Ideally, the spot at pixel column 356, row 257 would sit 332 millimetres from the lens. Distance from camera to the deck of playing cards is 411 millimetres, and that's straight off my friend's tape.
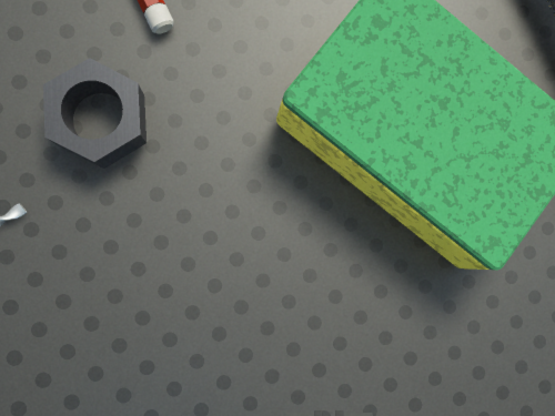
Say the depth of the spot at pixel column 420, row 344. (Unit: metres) Around 0.239 meters.
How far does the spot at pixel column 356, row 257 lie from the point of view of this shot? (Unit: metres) Around 0.24 meters.
